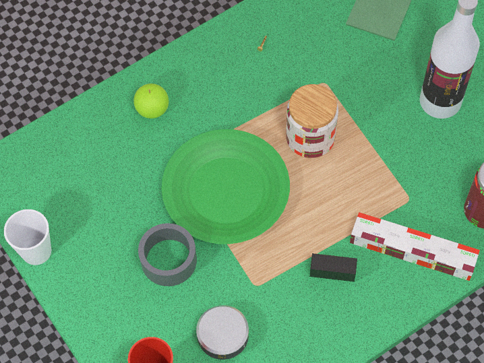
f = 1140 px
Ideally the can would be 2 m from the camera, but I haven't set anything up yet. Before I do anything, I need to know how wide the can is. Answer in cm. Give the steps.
Distance from the camera ≈ 184.0 cm
Endpoints: (196, 332), (248, 332)
Apparent size = 248 - 196 = 52 px
Physical size = distance from the camera · apparent size / focal length = 184.0 · 52 / 1140 = 8.4 cm
